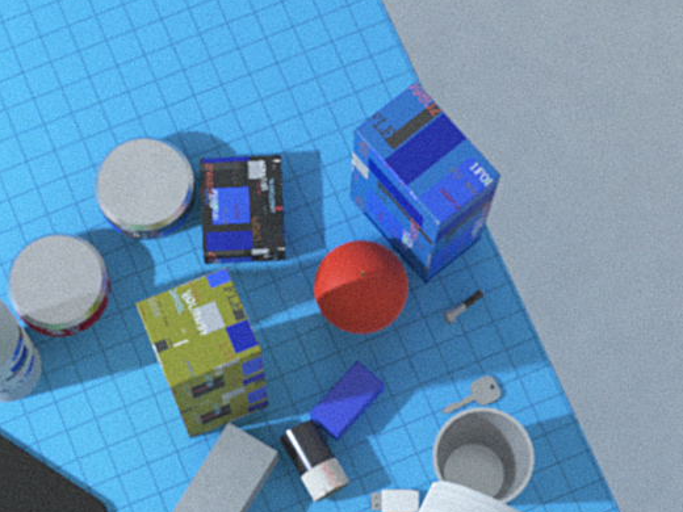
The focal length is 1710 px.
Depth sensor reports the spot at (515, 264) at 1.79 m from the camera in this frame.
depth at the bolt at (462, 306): 1.16 m
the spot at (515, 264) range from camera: 1.79 m
